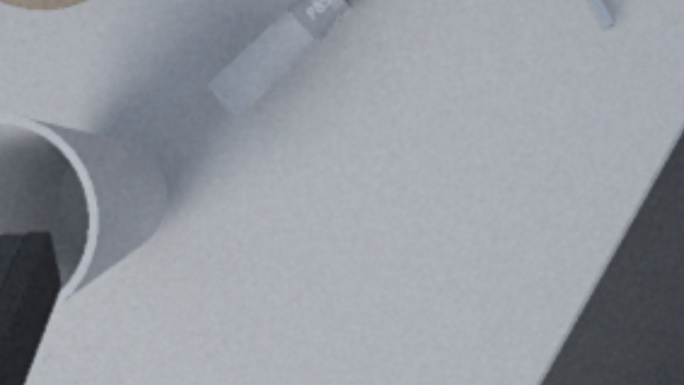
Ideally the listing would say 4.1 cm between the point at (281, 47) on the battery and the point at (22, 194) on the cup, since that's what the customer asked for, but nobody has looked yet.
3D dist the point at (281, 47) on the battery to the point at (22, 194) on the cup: 11.8 cm
